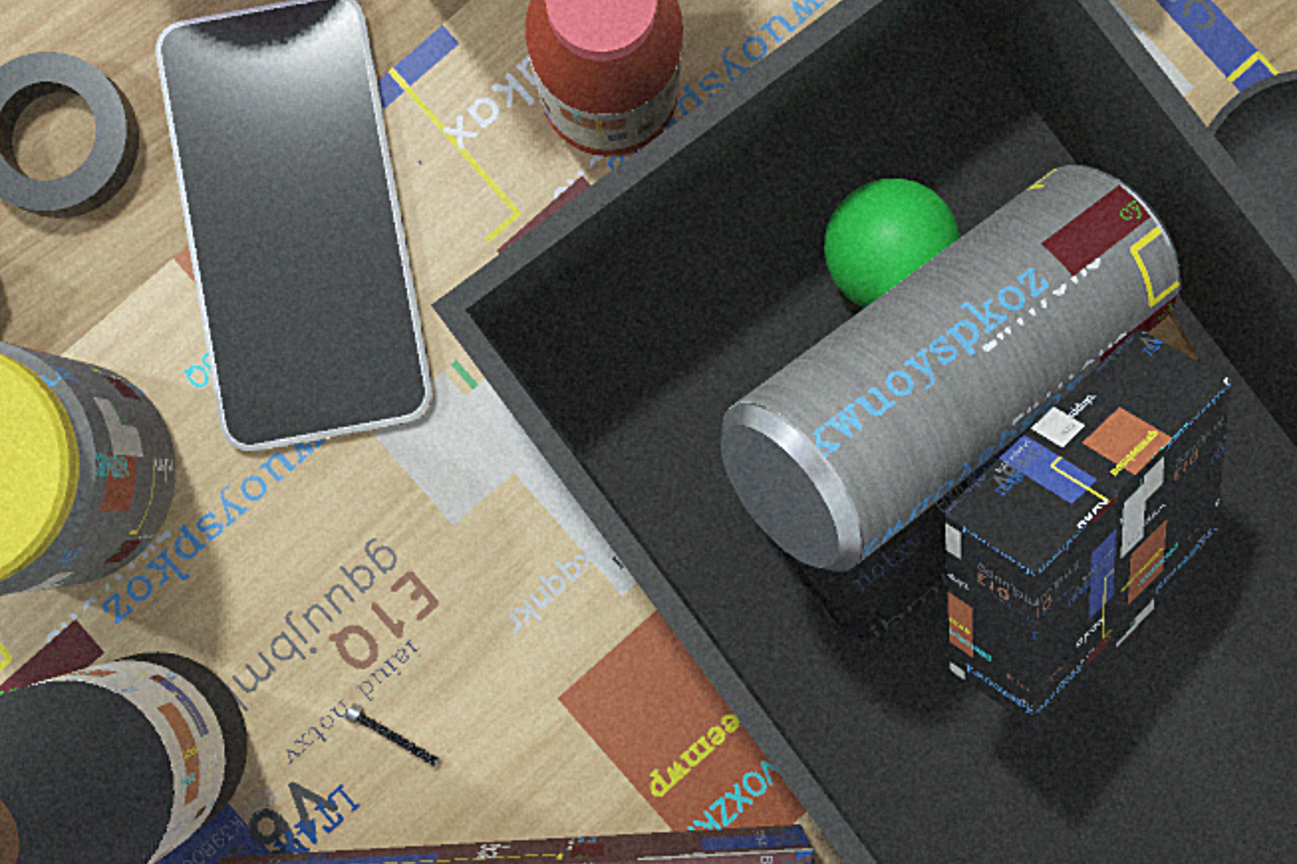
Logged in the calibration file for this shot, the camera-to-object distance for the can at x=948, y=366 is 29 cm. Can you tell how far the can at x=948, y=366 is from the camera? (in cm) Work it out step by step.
Depth = 29.0 cm (from the question)
No estimate is needed, so the answer is 29.0 cm.
